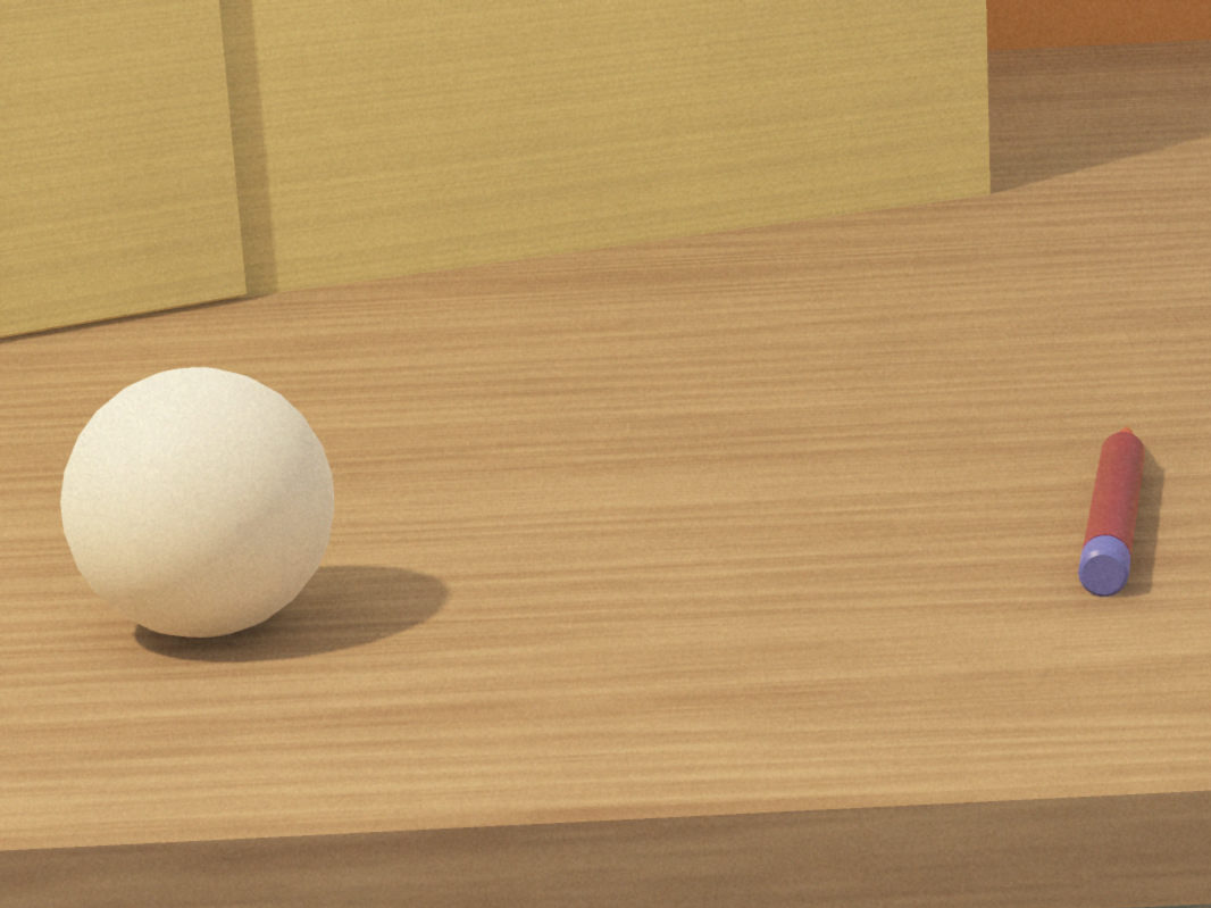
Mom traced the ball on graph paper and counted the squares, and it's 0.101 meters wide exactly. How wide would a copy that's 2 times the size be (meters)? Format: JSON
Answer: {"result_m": 0.202}
